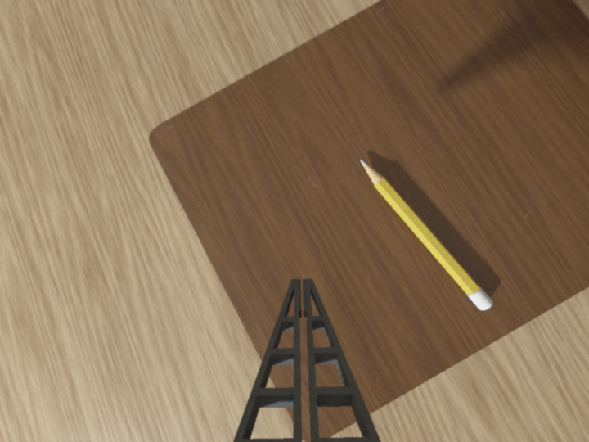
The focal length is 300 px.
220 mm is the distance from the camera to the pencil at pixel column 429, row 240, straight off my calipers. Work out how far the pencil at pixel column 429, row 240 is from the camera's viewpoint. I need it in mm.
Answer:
220 mm
